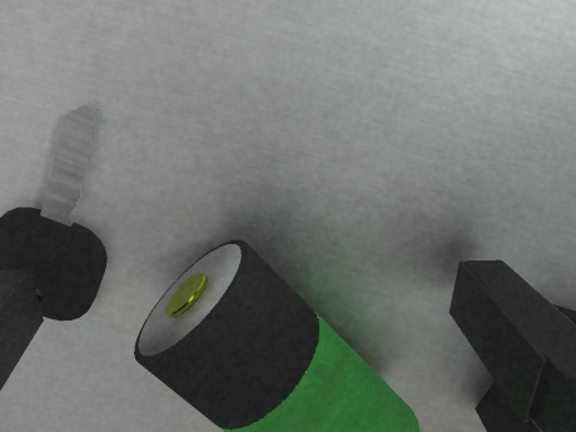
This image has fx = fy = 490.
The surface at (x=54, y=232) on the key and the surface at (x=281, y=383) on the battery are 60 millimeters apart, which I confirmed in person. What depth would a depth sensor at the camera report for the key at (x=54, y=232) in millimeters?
105 millimeters
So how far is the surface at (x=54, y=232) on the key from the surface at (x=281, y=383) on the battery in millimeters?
60 millimeters
